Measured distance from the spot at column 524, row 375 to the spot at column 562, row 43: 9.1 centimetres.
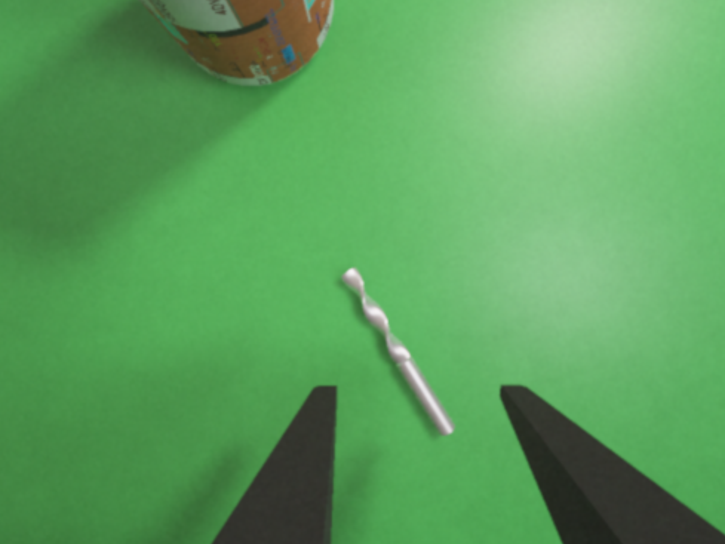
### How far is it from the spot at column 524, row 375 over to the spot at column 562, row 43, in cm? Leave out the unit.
9.1

